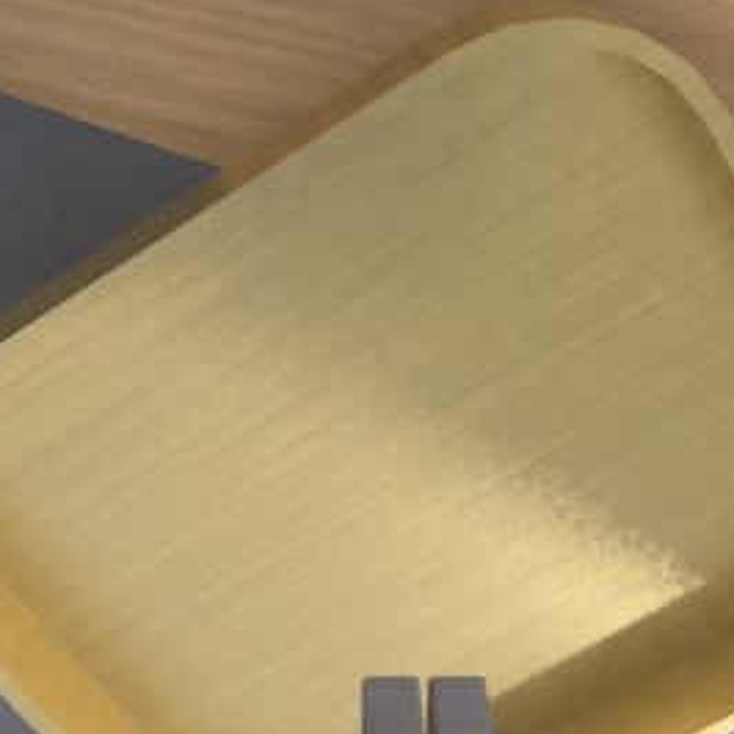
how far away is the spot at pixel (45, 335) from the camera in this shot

~20.3 cm

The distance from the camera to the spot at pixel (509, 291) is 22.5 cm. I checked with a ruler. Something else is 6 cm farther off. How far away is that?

28.5 cm

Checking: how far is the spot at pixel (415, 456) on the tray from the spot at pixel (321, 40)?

~8.6 cm

